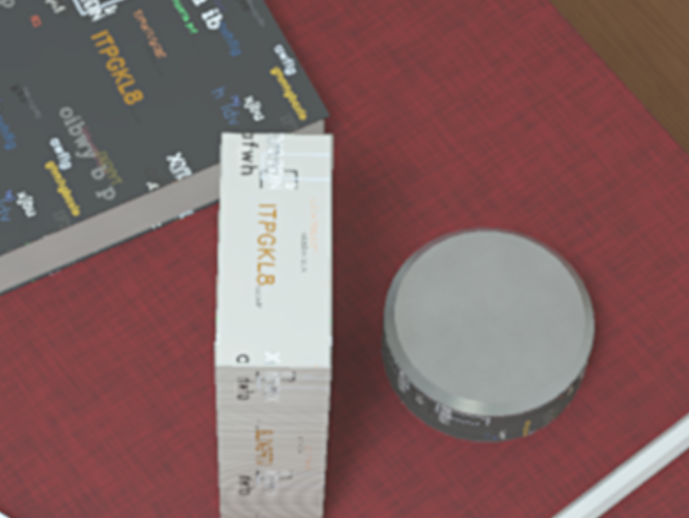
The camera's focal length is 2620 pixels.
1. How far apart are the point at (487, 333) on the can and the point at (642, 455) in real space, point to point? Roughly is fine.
0.08 m
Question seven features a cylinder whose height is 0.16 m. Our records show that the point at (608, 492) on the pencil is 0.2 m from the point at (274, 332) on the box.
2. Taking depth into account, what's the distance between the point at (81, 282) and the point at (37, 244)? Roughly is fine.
0.03 m
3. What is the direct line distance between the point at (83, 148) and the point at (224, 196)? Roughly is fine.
0.17 m
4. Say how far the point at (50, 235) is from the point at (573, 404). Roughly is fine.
0.22 m
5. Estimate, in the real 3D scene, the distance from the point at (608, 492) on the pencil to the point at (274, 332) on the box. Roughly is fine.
0.2 m
